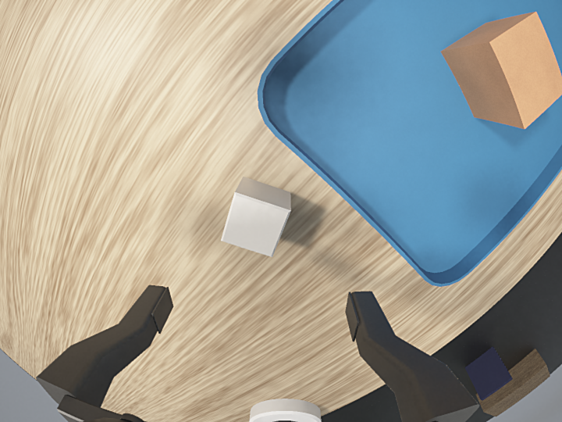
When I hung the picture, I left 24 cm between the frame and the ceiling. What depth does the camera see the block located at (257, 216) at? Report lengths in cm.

14.5 cm.

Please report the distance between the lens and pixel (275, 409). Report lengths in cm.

25.9 cm.

